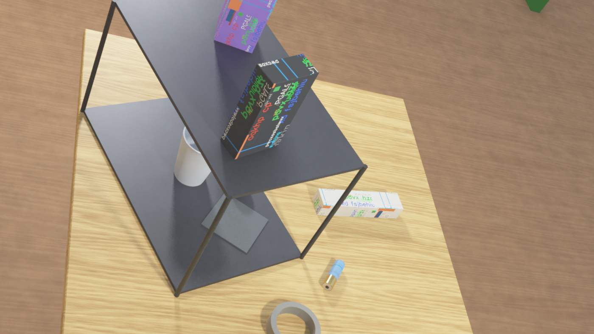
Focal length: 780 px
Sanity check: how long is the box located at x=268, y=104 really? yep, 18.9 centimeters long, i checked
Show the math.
True span = 18.9 cm, as given
There's nothing to calculate: the length is 18.9 cm.
